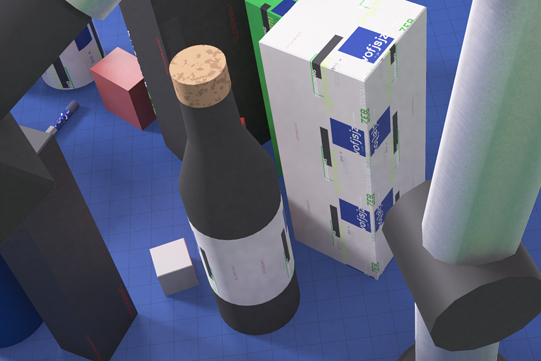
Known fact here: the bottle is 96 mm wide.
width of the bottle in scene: 96 mm.
